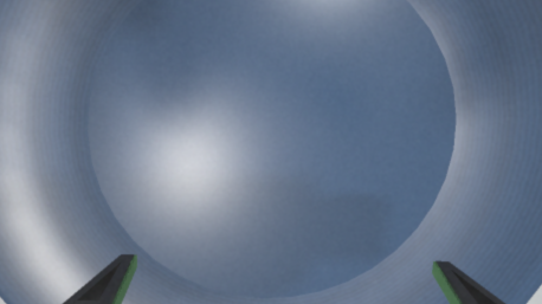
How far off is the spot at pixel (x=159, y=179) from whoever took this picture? About 22.6 centimeters
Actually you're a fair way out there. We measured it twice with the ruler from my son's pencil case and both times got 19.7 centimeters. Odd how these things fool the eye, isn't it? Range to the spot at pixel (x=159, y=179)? 19.7 centimeters
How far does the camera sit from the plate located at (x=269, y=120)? About 19.1 centimeters
